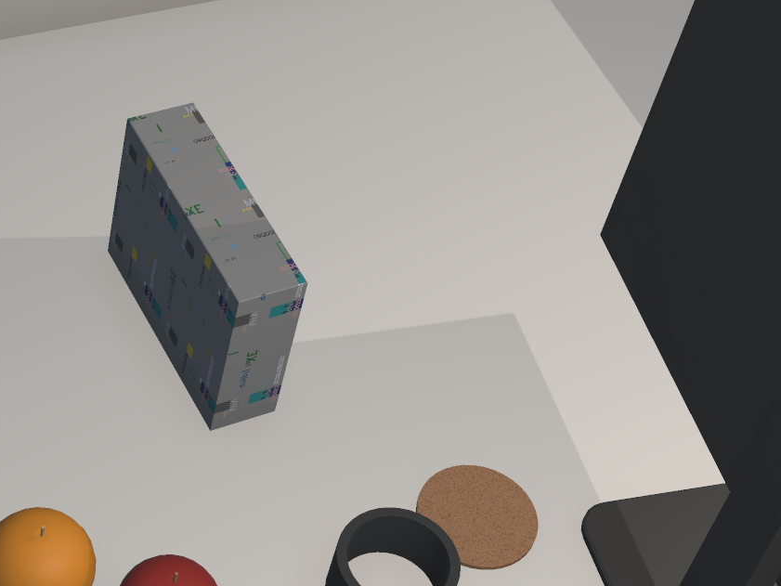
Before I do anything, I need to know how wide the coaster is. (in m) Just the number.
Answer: 0.09
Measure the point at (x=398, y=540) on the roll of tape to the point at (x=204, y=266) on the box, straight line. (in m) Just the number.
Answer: 0.25
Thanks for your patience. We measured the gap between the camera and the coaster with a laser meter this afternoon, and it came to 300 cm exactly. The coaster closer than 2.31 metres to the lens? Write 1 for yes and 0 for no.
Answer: 0
